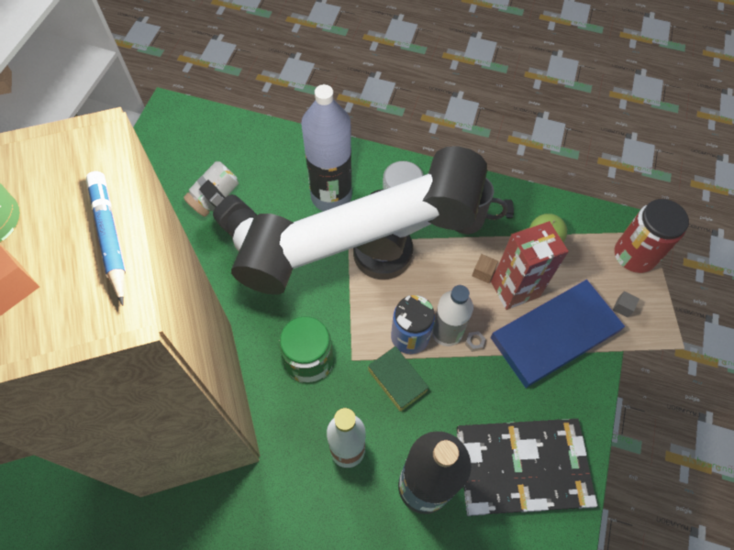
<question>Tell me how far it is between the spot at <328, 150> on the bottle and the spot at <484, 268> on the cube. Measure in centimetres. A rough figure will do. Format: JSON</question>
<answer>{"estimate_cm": 38}</answer>
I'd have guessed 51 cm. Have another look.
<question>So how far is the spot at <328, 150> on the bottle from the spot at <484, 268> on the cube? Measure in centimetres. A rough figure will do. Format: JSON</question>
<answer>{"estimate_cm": 38}</answer>
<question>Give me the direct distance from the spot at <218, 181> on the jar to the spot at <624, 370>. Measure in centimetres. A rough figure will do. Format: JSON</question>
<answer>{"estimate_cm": 139}</answer>
